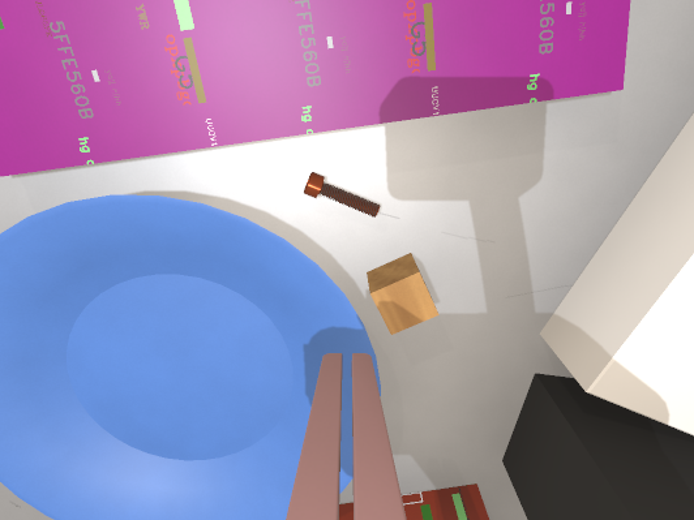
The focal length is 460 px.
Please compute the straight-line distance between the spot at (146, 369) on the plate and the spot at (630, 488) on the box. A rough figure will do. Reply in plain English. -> Measured in 3D, the distance from the spot at (146, 369) on the plate to the spot at (630, 488) on the box is 0.2 m.
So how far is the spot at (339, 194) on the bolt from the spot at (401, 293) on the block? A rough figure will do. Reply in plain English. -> Measured in 3D, the distance from the spot at (339, 194) on the bolt to the spot at (401, 293) on the block is 0.05 m.
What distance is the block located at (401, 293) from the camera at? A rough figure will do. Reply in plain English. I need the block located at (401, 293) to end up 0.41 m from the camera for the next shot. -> Seen from the camera, the block located at (401, 293) lies at a depth of 0.18 m.
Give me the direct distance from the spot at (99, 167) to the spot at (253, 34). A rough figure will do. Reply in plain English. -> The distance from the spot at (99, 167) to the spot at (253, 34) is 0.08 m.
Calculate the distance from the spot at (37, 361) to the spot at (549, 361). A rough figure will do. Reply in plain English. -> Between the spot at (37, 361) and the spot at (549, 361), the distance is 0.24 m.
